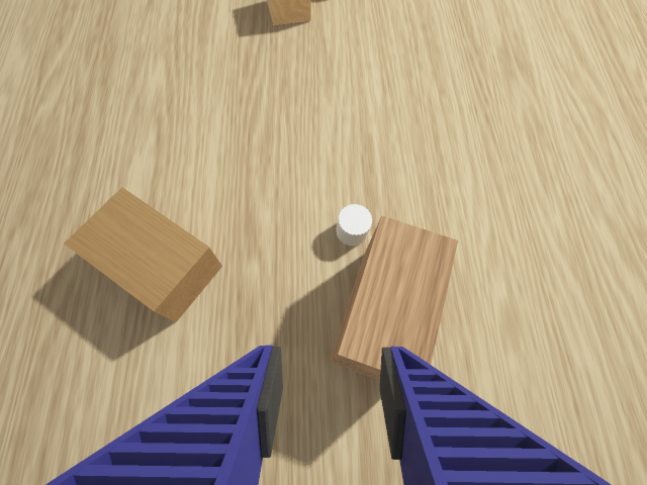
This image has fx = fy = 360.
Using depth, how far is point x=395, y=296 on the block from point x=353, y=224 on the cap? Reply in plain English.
It's about 65 mm.
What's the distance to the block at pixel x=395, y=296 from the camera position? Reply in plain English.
Around 162 mm.
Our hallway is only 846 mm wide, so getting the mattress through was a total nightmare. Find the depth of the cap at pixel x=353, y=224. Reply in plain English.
Close to 215 mm.
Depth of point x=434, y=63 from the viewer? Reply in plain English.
Roughly 290 mm.
